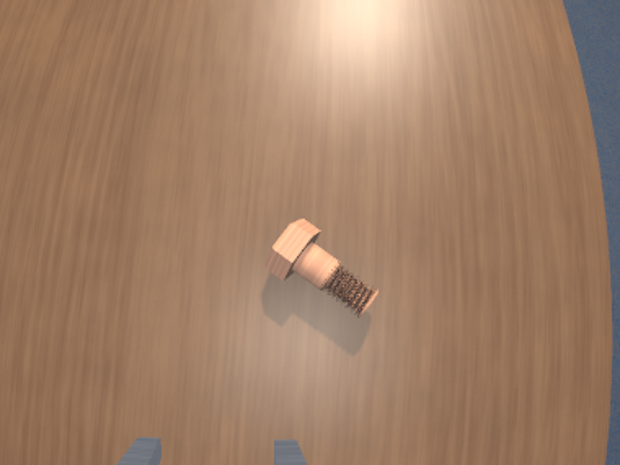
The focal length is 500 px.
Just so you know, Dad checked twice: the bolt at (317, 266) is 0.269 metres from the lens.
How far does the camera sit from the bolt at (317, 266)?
0.269 metres
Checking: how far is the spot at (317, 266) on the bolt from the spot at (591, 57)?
1.505 metres
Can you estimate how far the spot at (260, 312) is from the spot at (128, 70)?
0.196 metres
